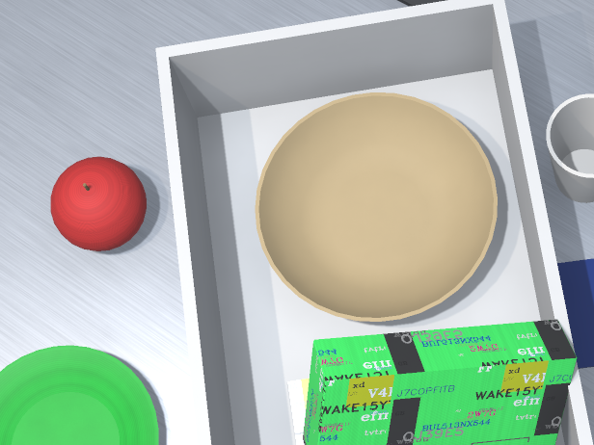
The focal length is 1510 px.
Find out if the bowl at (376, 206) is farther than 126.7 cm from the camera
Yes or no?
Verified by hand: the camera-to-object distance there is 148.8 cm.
Yes.
